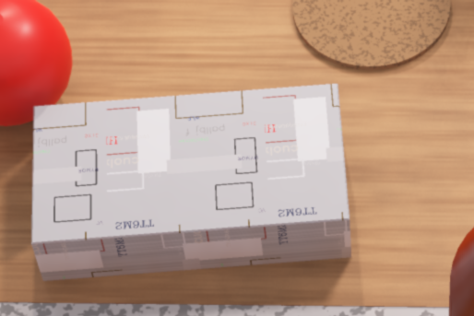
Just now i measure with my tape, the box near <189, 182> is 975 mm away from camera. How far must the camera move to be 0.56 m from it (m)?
0.415 m

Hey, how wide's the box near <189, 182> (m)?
0.095 m

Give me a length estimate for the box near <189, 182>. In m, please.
0.162 m

